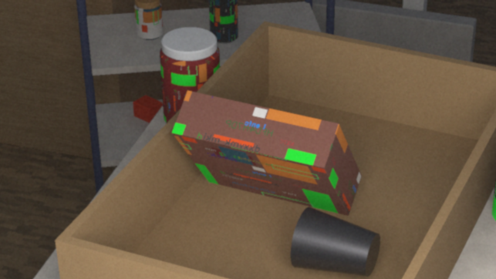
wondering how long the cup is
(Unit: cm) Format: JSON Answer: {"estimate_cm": 11}
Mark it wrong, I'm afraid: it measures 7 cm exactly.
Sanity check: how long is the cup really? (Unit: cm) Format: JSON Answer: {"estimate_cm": 7}
